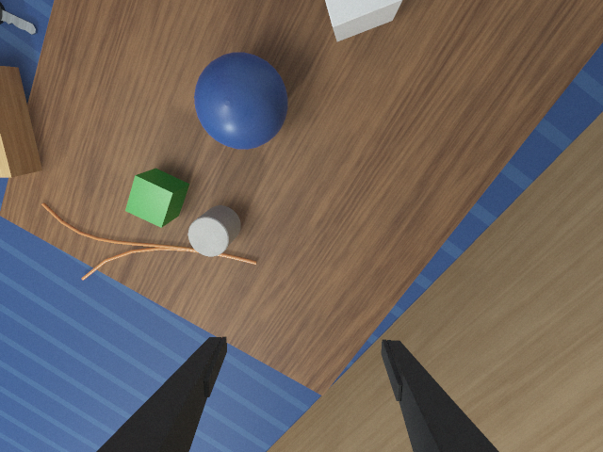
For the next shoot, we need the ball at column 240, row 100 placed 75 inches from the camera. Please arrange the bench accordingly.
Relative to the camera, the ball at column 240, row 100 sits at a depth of 9.4 inches.
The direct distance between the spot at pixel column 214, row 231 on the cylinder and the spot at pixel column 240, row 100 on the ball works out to 4.4 inches.
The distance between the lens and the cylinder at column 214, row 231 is 12 inches.
